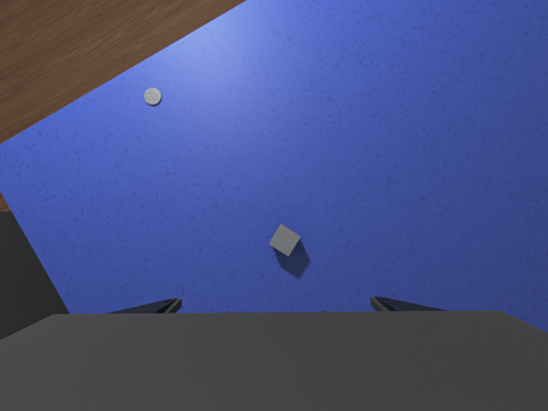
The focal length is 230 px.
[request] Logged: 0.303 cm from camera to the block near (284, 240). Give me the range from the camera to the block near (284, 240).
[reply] That 0.303 cm doesn't fit this picture. I'd estimate 0.303 m.
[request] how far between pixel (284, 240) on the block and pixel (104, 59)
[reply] 1.562 m
